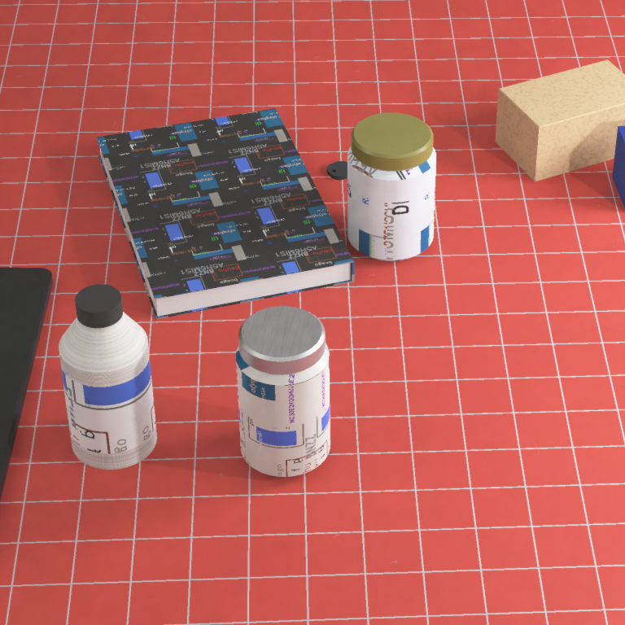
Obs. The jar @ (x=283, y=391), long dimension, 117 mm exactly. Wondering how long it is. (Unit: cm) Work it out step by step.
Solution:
True size = 11.7 cm (your figure)
There's nothing to calculate: the length is 11.7 cm.
